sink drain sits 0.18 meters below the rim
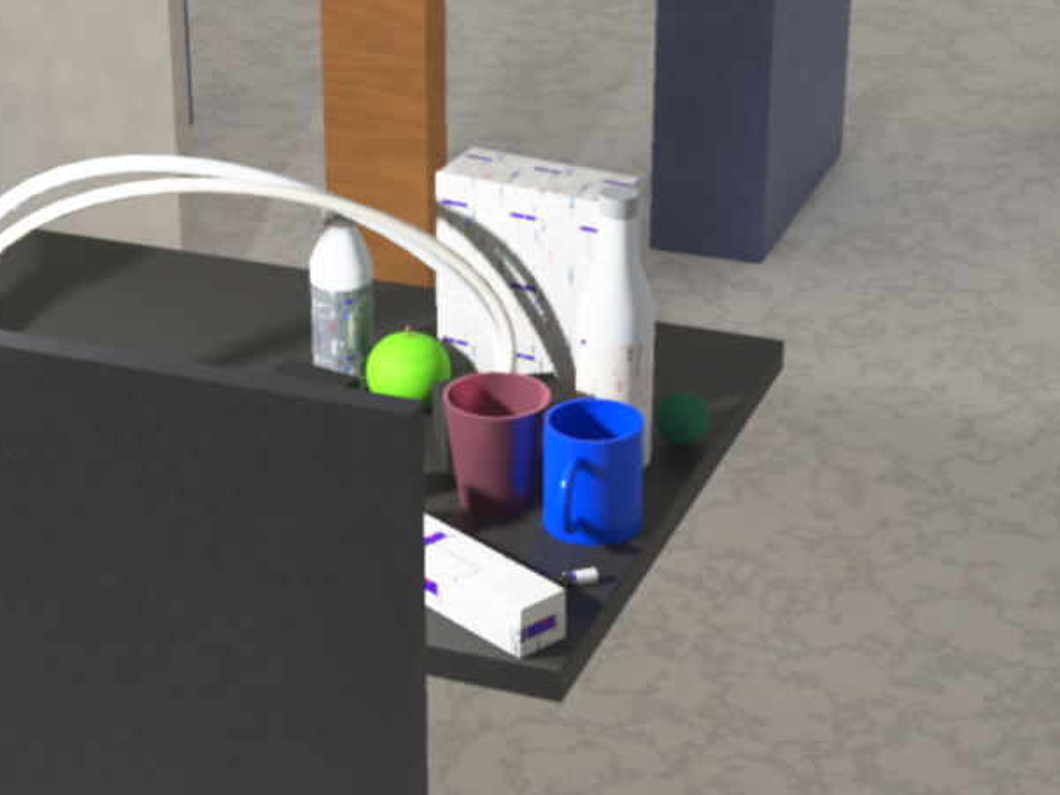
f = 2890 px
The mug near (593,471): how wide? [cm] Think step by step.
Distance ~ 219.9 cm
Edges: (544, 471), (642, 471)
Size in pixels = 642 - 544 = 98 px
Real size = distance * size in pixels / focal length = 219.9 * 98 / 2890 = 7.5 cm
